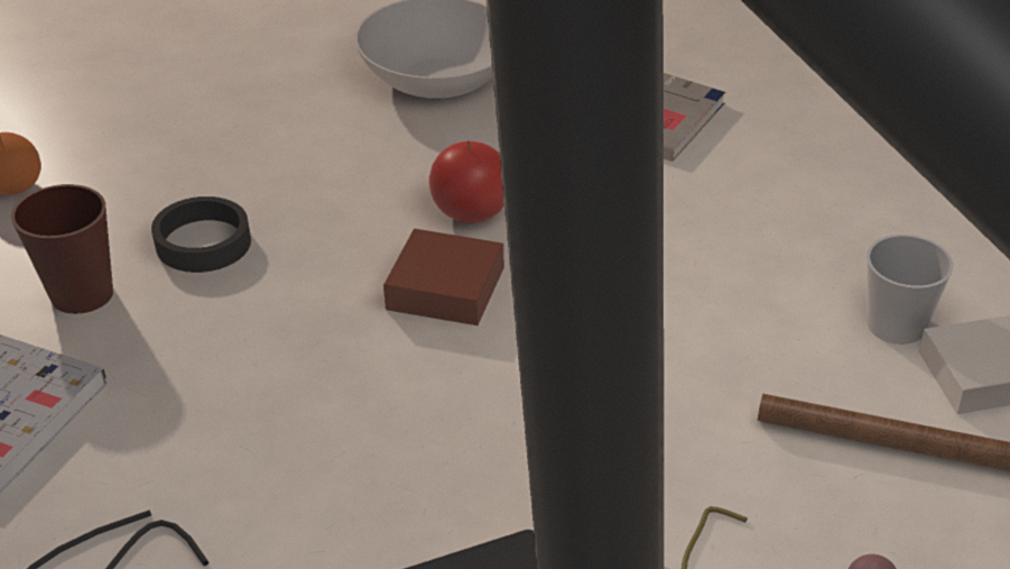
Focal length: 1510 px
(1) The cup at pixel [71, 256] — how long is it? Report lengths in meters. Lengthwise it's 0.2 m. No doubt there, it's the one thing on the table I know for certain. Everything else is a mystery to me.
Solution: 0.2 m.
